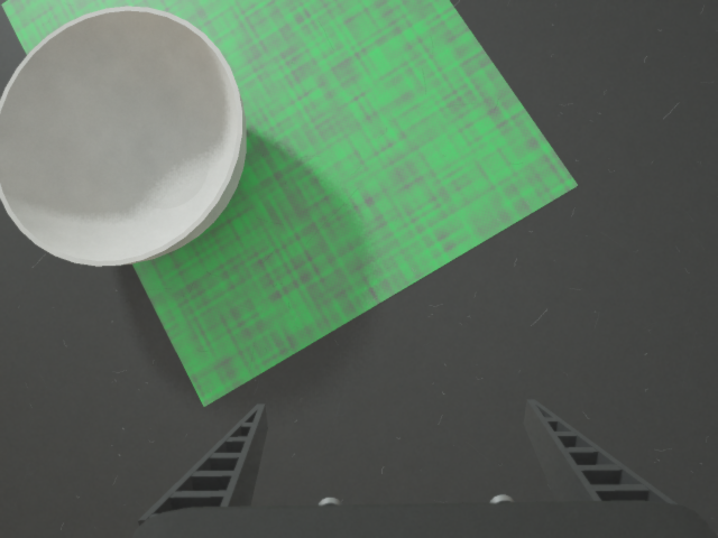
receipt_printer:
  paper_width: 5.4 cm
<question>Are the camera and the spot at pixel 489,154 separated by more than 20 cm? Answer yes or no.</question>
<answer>Yes.</answer>
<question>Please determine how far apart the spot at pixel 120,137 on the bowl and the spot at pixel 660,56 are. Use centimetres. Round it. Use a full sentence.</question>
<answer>The vector from the spot at pixel 120,137 on the bowl to the spot at pixel 660,56 has a length of 39 cm.</answer>
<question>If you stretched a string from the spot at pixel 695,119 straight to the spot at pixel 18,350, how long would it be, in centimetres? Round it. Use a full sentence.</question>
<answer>From the spot at pixel 695,119 to the spot at pixel 18,350 it is 51 cm.</answer>
